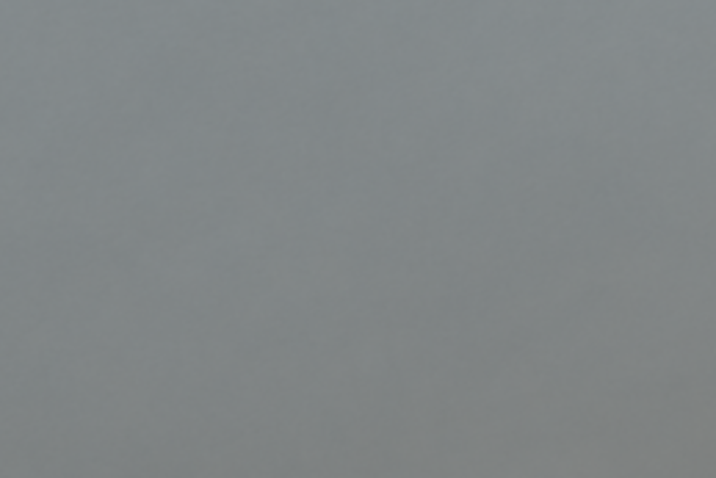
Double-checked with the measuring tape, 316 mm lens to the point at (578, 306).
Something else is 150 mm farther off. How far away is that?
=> 466 mm.
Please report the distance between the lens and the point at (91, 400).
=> 294 mm.
